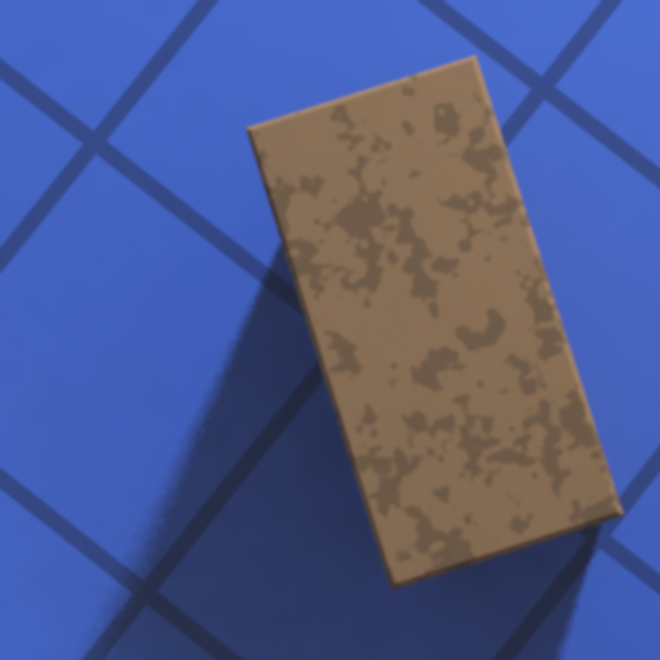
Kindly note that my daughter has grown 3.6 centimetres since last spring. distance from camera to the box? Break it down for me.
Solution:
True size ≈ 6.9 cm
Edge pixels: (359, 91), (507, 552)
Apparent size = √((507 − 359)² + (552 − 91)²) = 484 px
Focal length ≈ 1640 px
Depth = focal length × true size / apparent size = 1640 × 6.9 / 484 = 23.4 cm
